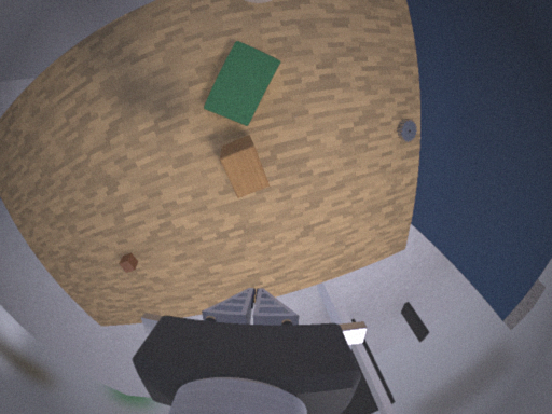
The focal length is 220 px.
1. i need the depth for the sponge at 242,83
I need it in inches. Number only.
11
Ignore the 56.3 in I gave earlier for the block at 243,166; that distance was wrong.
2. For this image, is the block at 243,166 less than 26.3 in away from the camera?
Yes.
